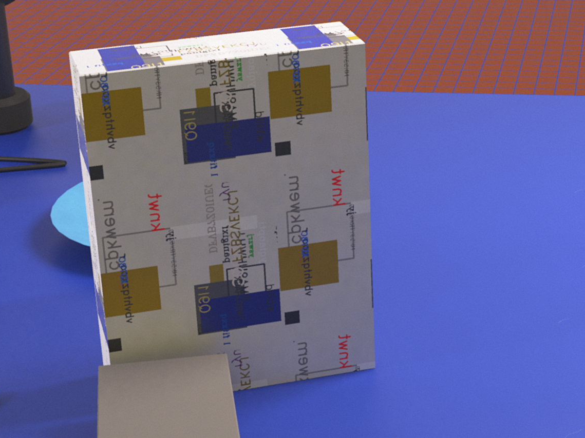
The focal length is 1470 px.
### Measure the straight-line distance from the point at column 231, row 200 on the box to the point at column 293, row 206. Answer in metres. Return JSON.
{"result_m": 0.042}

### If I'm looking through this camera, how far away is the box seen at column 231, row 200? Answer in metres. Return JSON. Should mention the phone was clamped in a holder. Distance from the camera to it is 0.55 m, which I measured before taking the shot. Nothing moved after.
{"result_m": 0.55}

